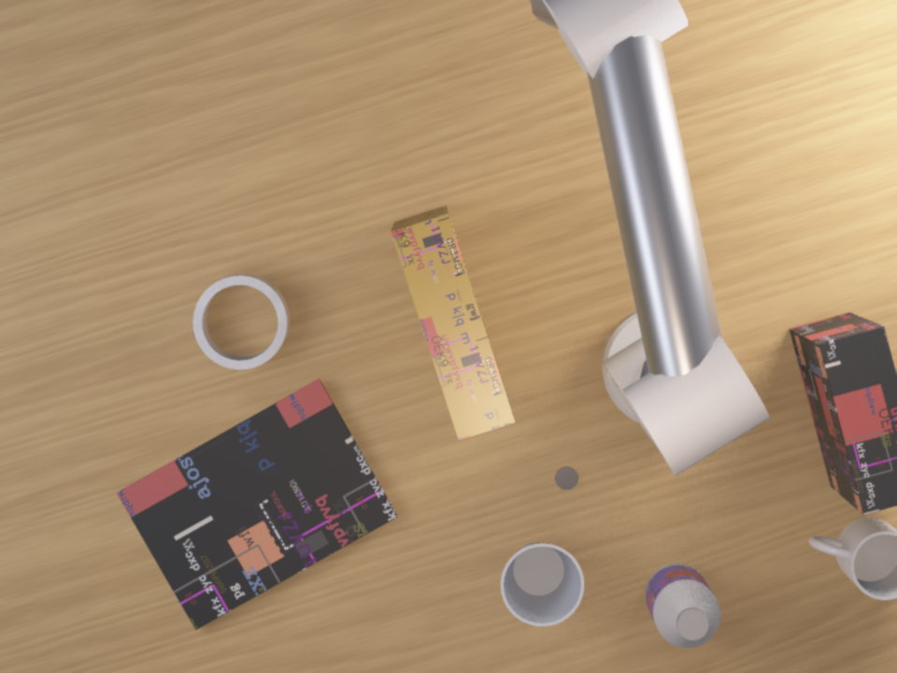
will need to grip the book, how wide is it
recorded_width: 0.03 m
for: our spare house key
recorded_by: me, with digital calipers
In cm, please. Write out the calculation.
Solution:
Distance from the camera: about 273.4 cm
Edges: (218, 435), (296, 573)
Span in pixels = sqrt((296 - 218)^2 + (573 - 435)^2) = 159 px
Focal length: about 2690 px
Physical span = distance from the camera * span in pixels / focal length = 273.4 * 159 / 2690 = 16.2 cm
